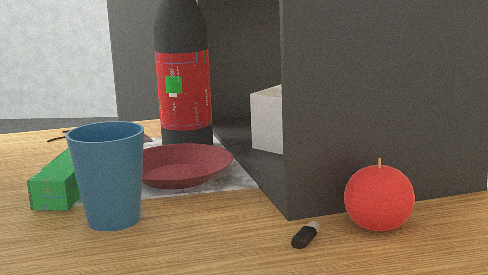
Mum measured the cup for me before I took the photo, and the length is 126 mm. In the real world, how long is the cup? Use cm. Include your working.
Real span ~ 12.6 cm (as stated)
There's nothing to calculate: the length is 12.6 cm.
